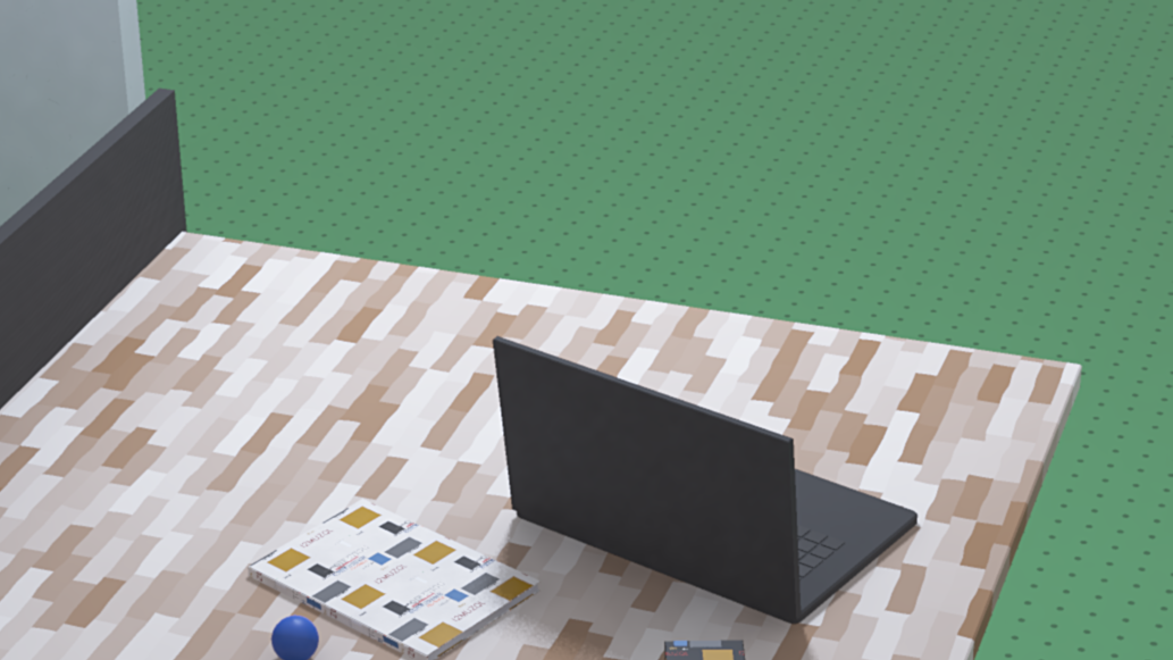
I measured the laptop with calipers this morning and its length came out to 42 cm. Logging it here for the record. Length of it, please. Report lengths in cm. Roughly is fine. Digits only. 42
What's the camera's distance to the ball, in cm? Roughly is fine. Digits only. 284
